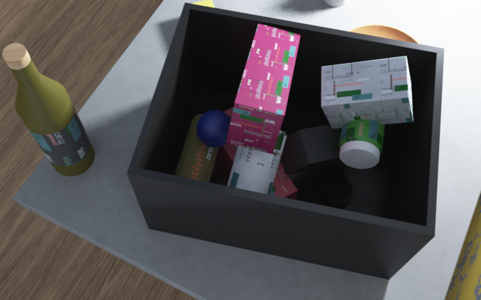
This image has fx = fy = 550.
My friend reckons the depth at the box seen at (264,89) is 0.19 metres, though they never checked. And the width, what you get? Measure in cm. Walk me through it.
Distance from the camera ~ 73.6 cm
Endpoints: (240, 82), (288, 94)
Size in the image = sqrt((288 - 240)**2 + (94 - 82)**2) = 49 px
Physical size = distance from the camera * size in the image / focal length = 73.6 * 49 / 550 = 6.6 cm
